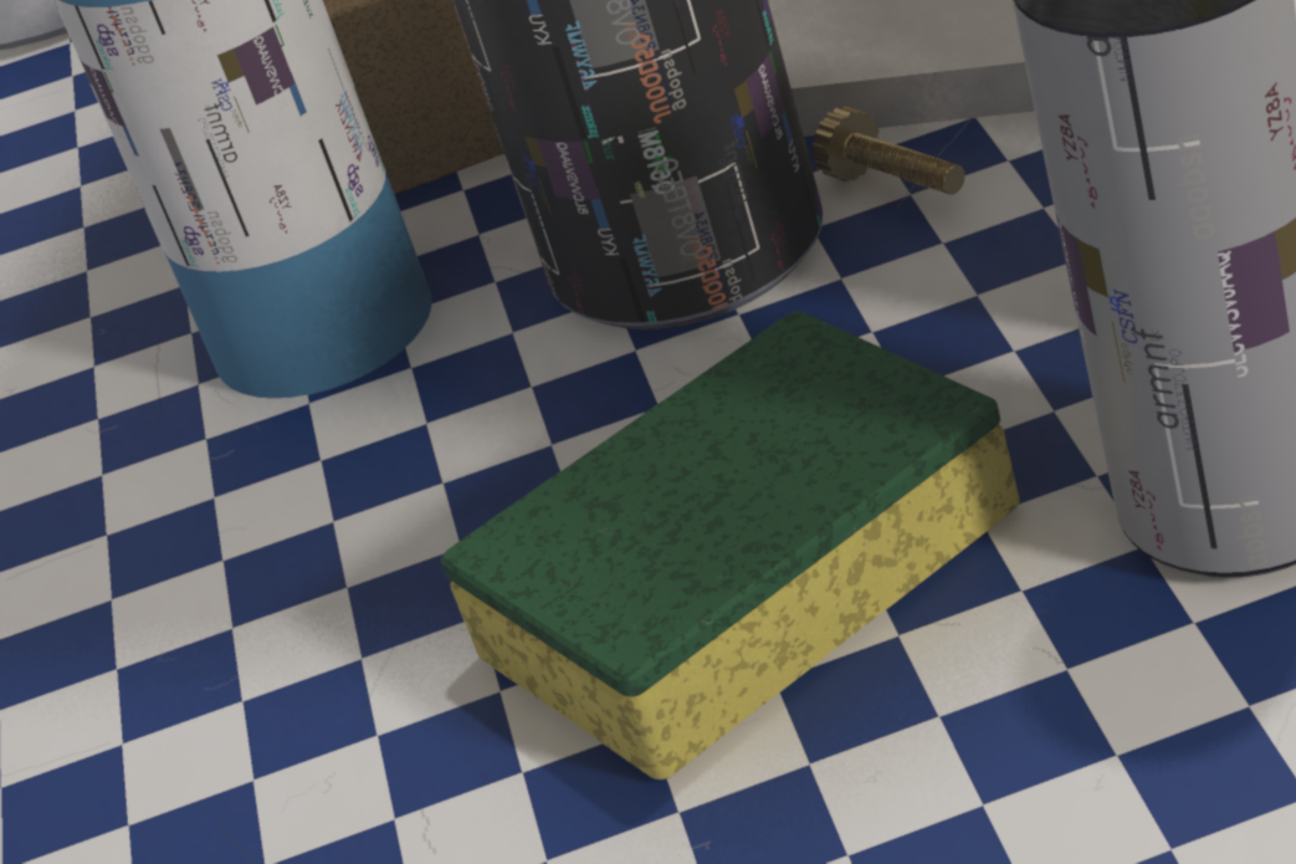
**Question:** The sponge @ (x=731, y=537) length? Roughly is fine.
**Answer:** 11 cm

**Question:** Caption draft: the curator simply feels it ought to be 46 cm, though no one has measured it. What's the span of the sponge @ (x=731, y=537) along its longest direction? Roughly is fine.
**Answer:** 11 cm

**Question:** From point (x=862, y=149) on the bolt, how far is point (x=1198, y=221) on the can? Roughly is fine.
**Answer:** 21 cm

